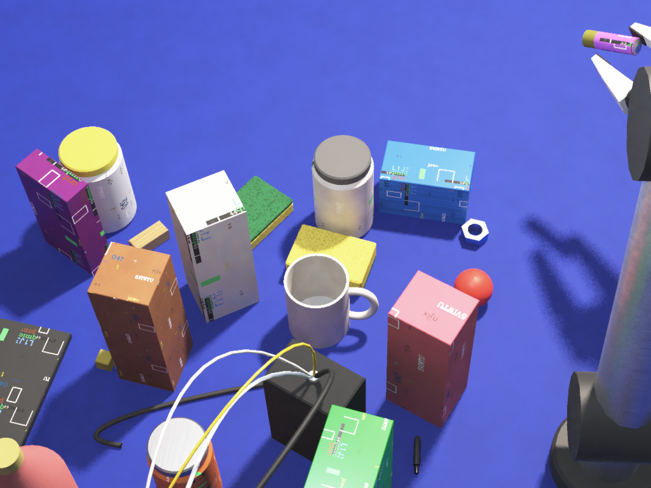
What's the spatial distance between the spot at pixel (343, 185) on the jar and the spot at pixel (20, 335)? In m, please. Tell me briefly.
Straight line: 0.46 m.

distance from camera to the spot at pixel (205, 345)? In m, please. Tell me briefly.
Depth: 1.45 m.

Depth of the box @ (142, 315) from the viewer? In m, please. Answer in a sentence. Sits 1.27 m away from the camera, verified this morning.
It's 1.27 m away.

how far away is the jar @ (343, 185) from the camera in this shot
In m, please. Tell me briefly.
1.44 m from the camera.

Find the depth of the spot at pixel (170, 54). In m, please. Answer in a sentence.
The depth is 1.75 m.

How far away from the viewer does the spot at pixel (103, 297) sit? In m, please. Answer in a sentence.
It's 1.26 m away.

